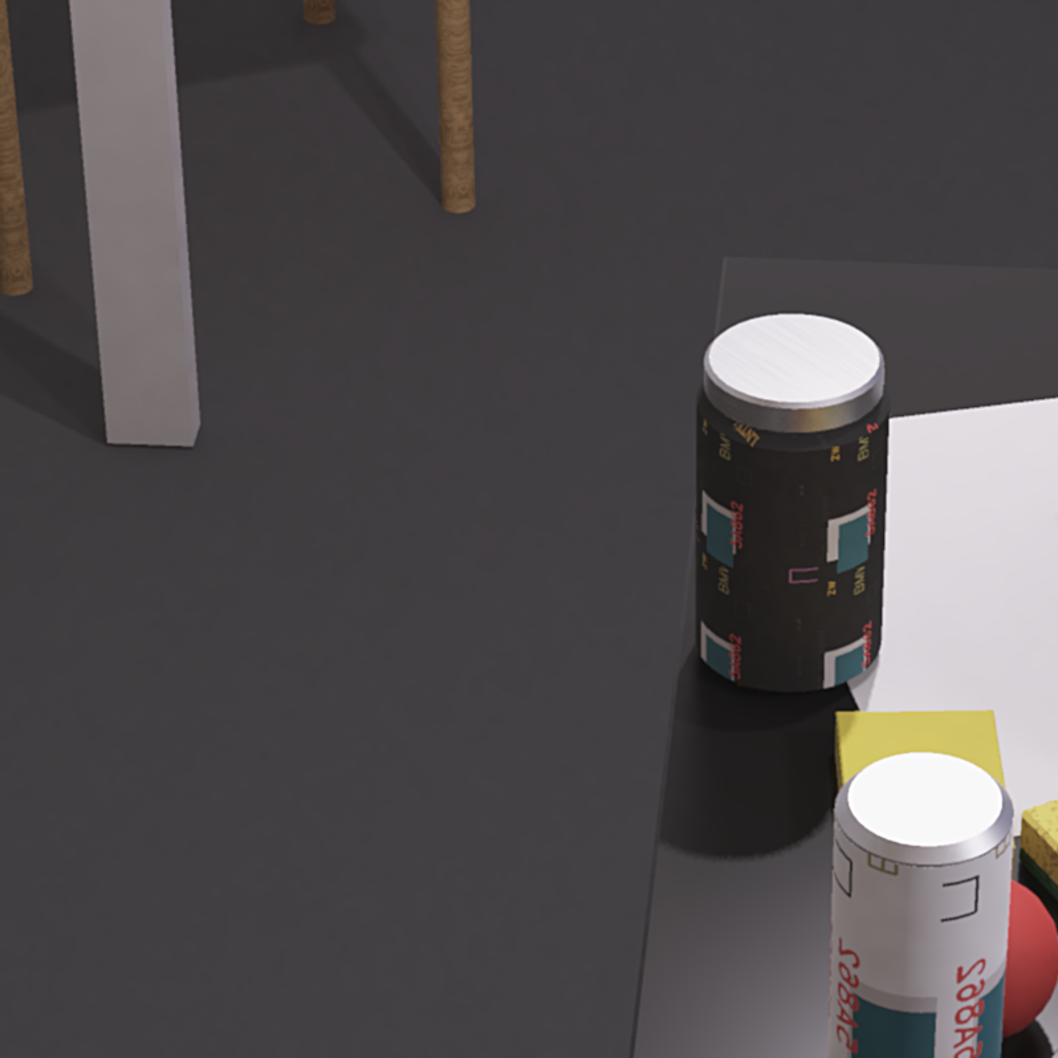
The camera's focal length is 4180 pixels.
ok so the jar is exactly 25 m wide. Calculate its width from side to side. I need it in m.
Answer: It looks closer to 0.08 m, so I'd double-check that 25 m.
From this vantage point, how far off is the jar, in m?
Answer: Maybe 1.68 m.
